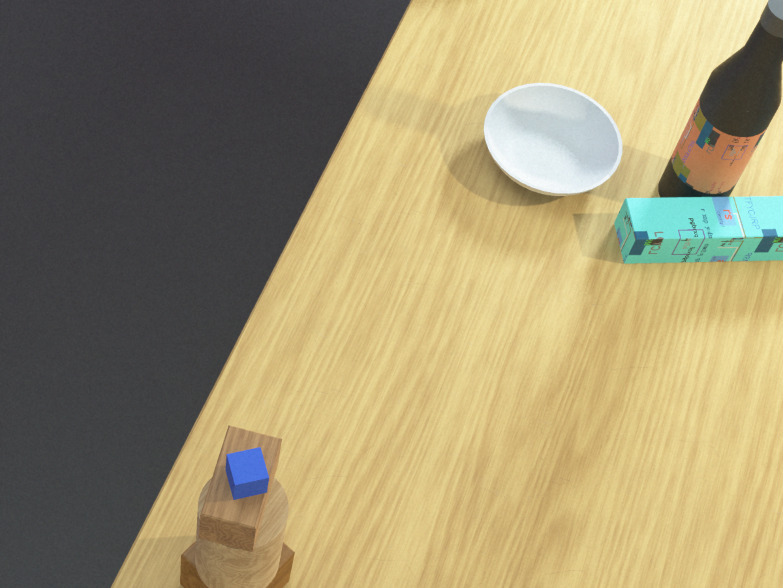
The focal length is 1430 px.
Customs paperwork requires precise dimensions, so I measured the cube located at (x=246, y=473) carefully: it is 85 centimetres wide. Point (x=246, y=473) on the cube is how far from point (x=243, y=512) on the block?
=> Approximately 2.6 centimetres.
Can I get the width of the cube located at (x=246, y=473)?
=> 85 centimetres can't be right. It looks like about 2.3 centimetres.
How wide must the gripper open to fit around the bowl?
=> Approximately 12.1 centimetres.
